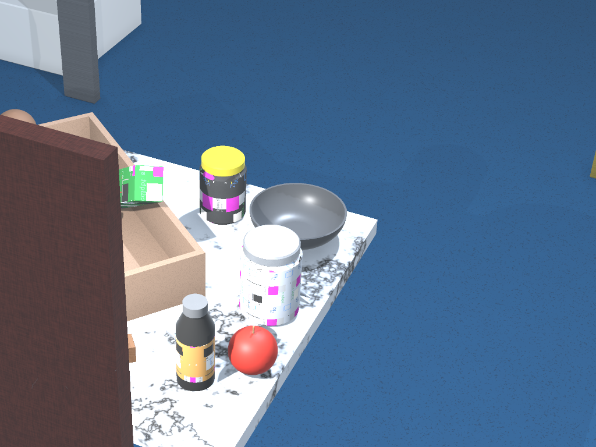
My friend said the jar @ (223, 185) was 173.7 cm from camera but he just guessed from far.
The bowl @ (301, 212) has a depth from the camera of 172.3 cm.
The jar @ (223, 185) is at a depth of 165.4 cm.
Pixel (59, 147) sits 83.9 cm from the camera.
